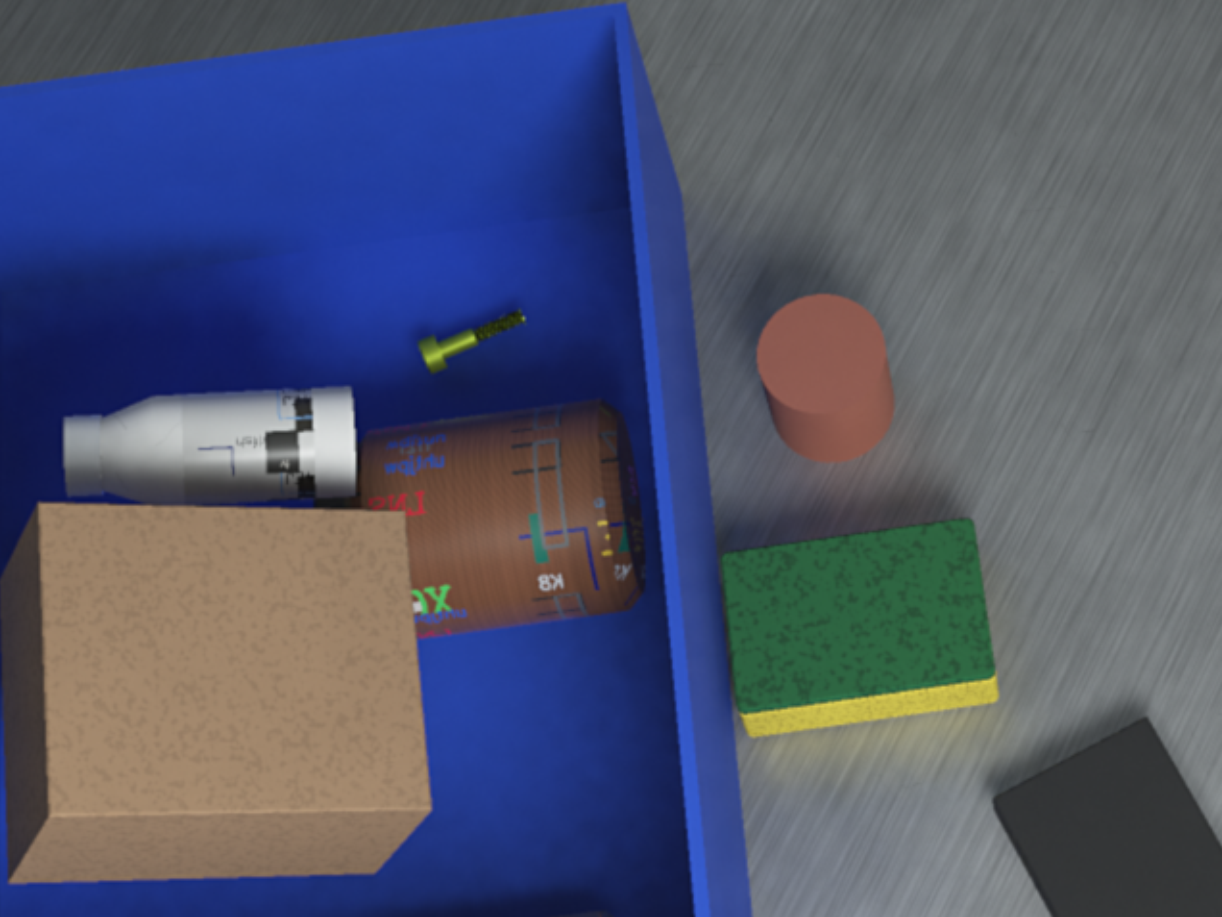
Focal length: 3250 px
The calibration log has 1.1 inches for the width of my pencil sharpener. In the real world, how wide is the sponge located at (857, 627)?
4 inches
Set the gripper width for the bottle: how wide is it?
1.6 inches
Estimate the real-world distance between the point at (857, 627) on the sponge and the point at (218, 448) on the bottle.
10.1 inches
